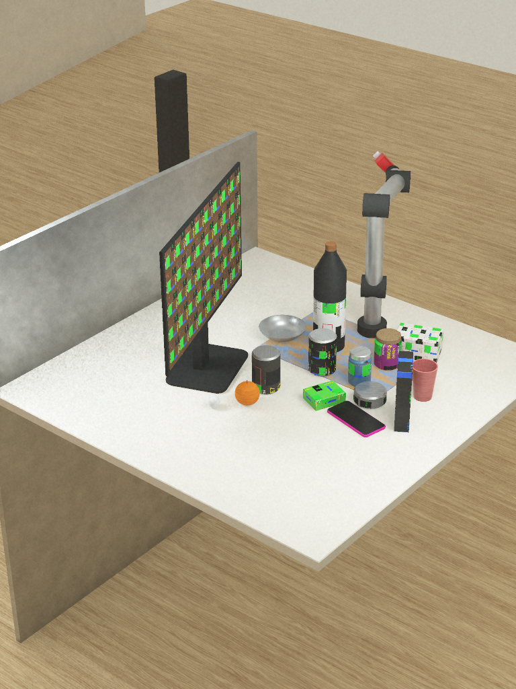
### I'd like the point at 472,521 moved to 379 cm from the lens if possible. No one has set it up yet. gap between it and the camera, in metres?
4.46

